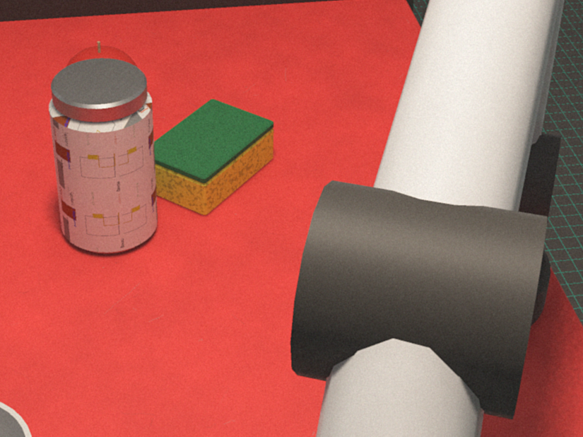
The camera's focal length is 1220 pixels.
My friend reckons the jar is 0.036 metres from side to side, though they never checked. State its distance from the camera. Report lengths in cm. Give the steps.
True span: about 7.3 cm
Edges: (54, 160), (154, 150)
Apparent span = sqrt((154 - 54)^2 + (160 - 150)^2) = 100 px
Depth = focal length * true span / apparent span = 1220 * 7.3 / 100 = 89.1 cm
